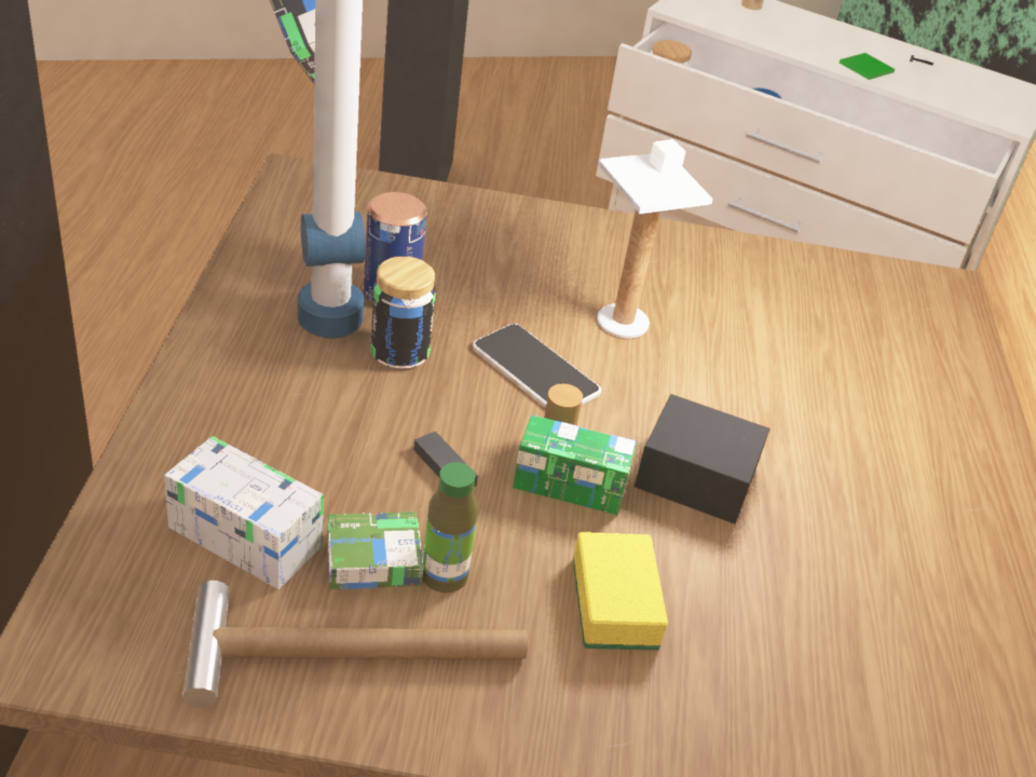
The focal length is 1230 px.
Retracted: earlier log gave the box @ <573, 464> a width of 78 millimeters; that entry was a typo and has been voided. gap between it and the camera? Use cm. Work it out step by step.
Real span ~ 7.5 cm
Edge pixels: (563, 501), (582, 428)
Span in the image = sqrt((582 - 563)**2 + (501 - 428)**2) = 75 px
Depth = focal length * real span / span in the image = 1230 * 7.5 / 75 = 123.0 cm
